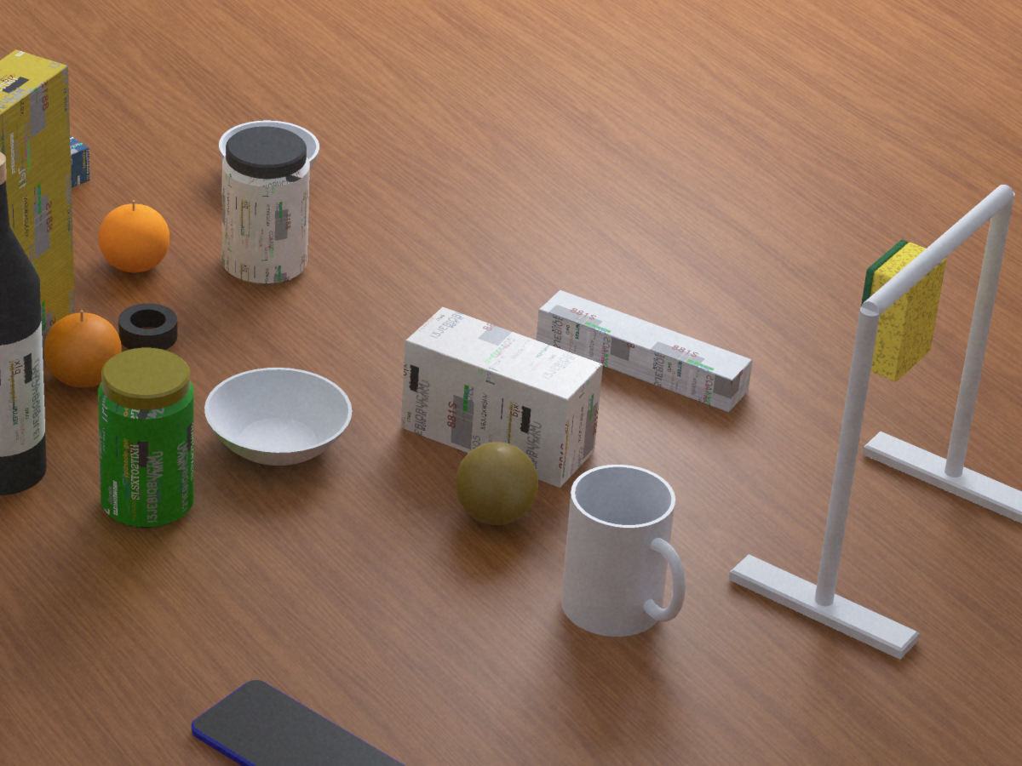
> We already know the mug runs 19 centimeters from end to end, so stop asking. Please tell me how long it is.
19 centimeters
